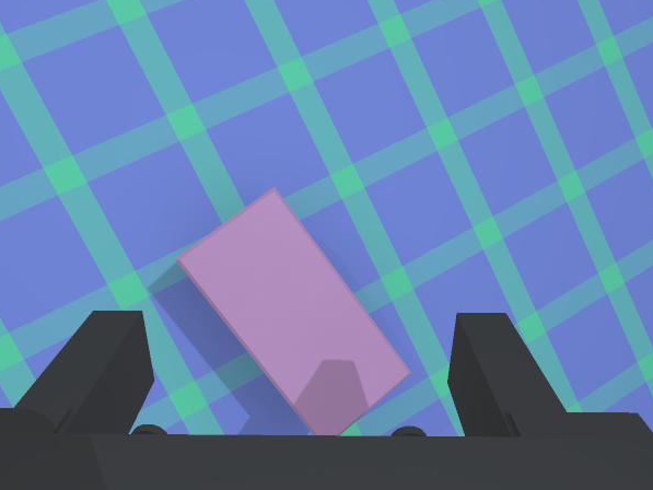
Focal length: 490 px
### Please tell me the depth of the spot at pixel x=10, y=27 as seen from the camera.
It's 162 millimeters away.

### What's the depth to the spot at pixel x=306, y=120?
About 184 millimeters.

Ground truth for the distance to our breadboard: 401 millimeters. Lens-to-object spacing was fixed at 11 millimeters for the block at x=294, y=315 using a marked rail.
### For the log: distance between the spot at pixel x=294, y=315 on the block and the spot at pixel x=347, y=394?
About 31 millimeters apart.

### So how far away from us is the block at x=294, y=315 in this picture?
That 11 millimeters doesn't fit this picture. I'd estimate 154 millimeters.

